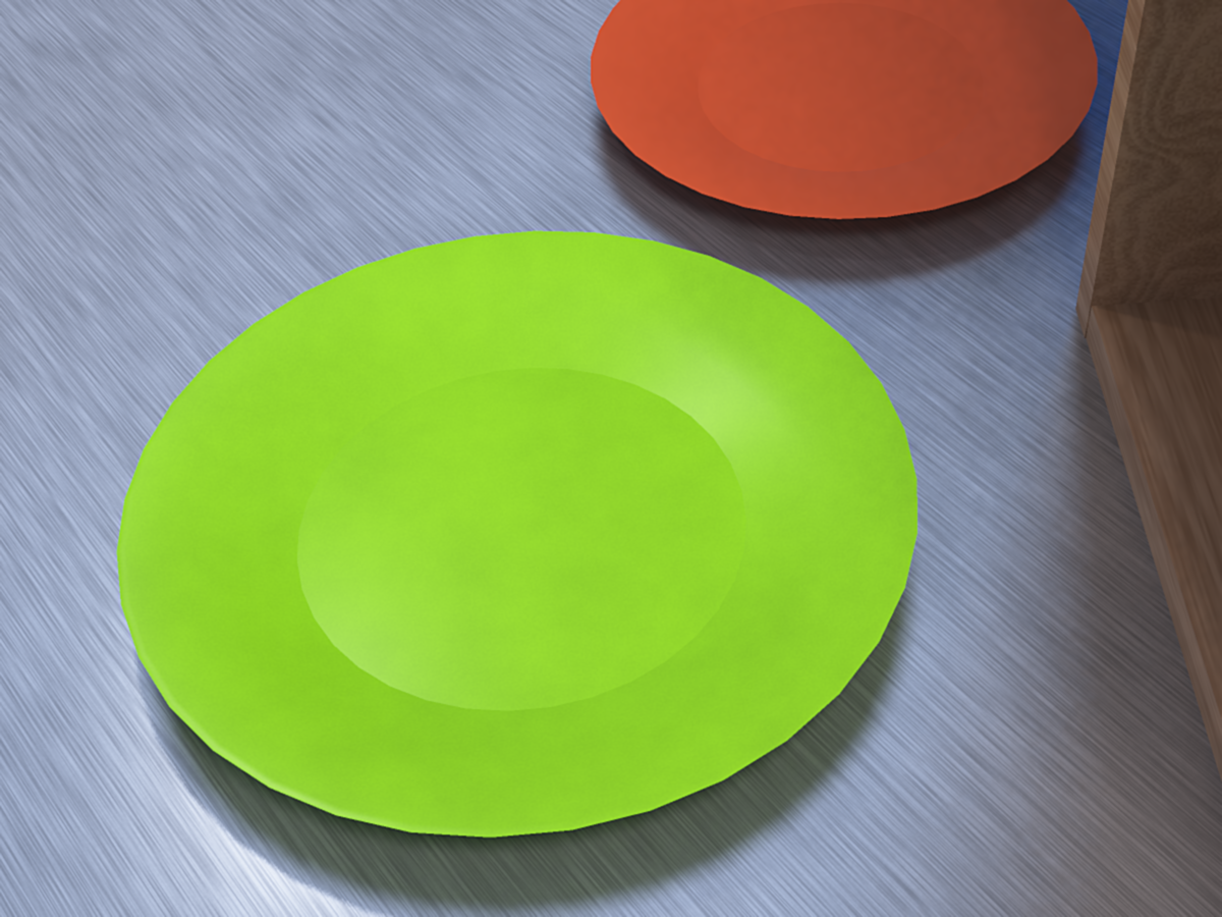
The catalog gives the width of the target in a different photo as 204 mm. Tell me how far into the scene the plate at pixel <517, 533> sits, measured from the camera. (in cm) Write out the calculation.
True size ≈ 25.3 cm
Edge pixels: (118, 569), (916, 497)
Size in pixels = √((916 − 118)² + (569 − 497)²) = 801 px
Focal length ≈ 1840 px
Distance = focal length × true size ÷ size in pixels = 1840 × 25.3 ÷ 801 = 58.1 cm
